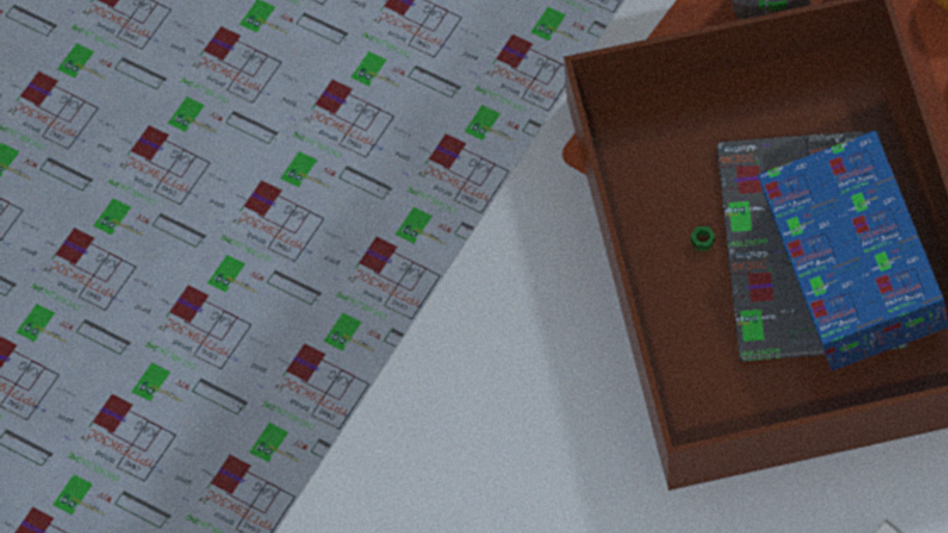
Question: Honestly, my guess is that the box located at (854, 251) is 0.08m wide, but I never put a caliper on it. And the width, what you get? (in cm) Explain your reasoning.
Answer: Depth ≈ 275.6 cm
Opposite edges: (794, 273), (913, 228)
Apparent span = √((913 - 794)² + (273 - 228)²) = 127 px
Focal length ≈ 3210 px
Real span = depth · apparent span / focal length = 275.6 · 127 / 3210 = 10.9 cm
